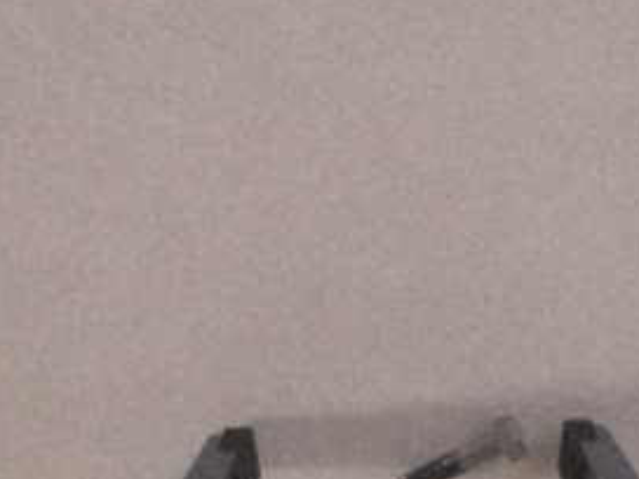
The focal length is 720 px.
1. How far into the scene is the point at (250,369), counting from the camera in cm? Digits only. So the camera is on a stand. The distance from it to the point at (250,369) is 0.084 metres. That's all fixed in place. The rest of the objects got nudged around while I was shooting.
8.4
